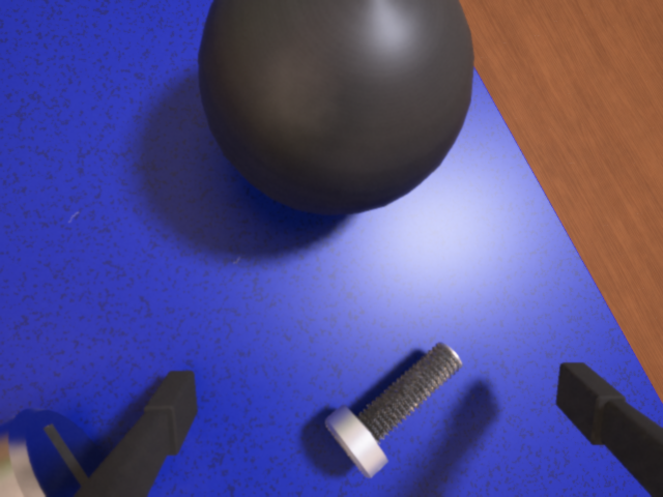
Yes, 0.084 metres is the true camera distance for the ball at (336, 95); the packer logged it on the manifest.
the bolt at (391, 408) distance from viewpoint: 0.123 metres
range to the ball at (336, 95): 0.084 metres
